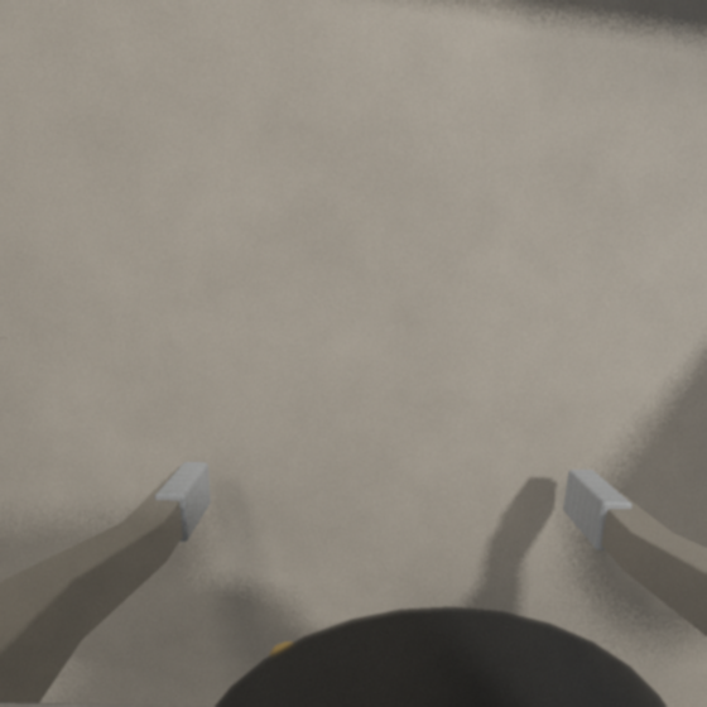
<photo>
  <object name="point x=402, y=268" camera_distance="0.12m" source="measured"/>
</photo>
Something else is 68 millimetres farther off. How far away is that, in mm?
188 millimetres
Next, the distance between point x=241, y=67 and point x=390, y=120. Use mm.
43 millimetres
